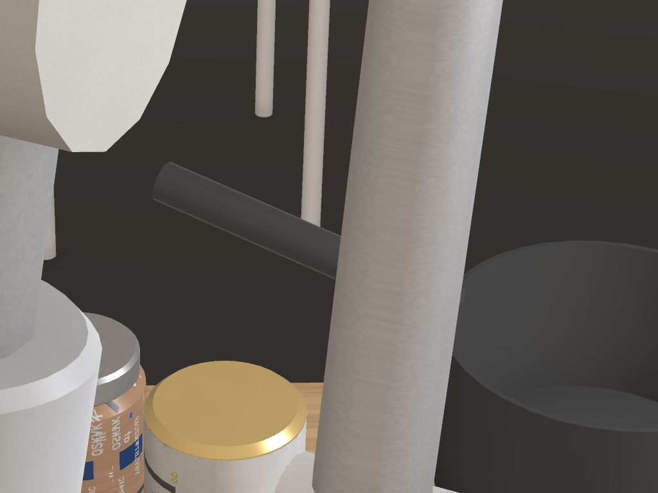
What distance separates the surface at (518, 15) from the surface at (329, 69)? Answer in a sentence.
A string stretched from the surface at (518, 15) to the surface at (329, 69) would measure 41.1 cm.
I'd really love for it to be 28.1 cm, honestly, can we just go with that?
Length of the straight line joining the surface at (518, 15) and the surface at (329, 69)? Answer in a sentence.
The 3D distance between the surface at (518, 15) and the surface at (329, 69) comes to 41.1 cm.
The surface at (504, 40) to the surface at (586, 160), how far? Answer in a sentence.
A straight line from the surface at (504, 40) to the surface at (586, 160) would be 43.1 cm long.
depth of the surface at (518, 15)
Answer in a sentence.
The distance between the lens and the surface at (518, 15) is 362.6 cm.
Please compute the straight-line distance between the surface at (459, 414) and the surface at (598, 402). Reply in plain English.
Straight-line distance, the surface at (459, 414) to the surface at (598, 402): 14.7 cm.
